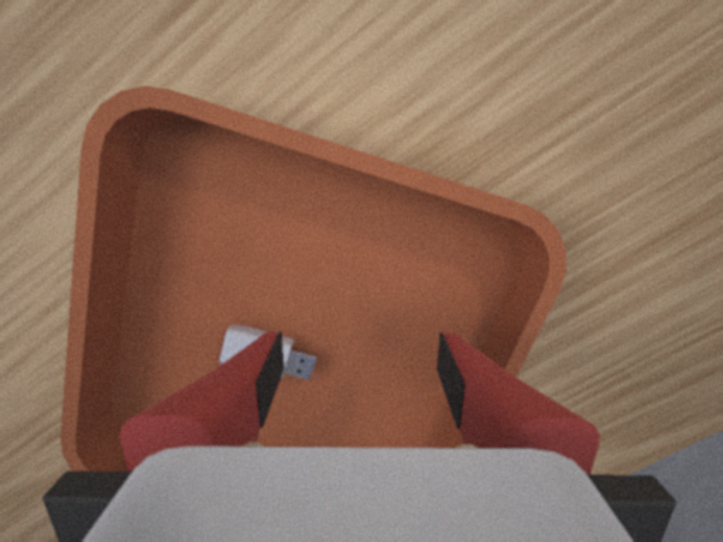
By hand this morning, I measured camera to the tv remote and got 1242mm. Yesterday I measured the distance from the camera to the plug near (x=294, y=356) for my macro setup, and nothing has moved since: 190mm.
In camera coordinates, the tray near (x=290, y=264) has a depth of 184mm.
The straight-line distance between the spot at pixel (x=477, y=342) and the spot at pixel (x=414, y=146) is 113mm.
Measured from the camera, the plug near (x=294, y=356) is 190mm away.
